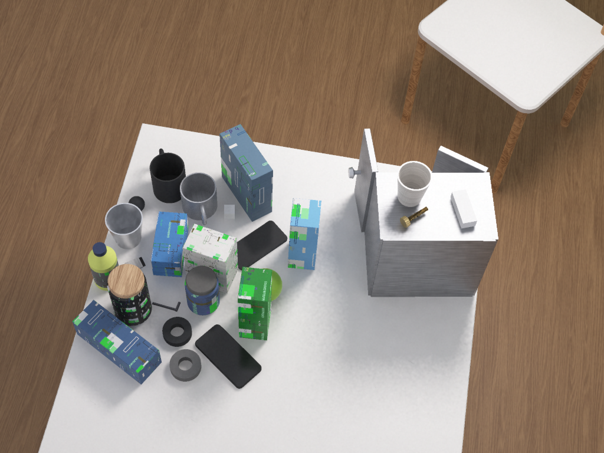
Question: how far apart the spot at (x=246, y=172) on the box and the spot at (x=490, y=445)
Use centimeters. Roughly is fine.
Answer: 111

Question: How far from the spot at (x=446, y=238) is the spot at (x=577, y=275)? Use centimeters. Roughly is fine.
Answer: 111

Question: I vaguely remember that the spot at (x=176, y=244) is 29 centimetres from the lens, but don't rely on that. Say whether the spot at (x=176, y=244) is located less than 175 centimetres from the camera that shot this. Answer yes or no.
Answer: no

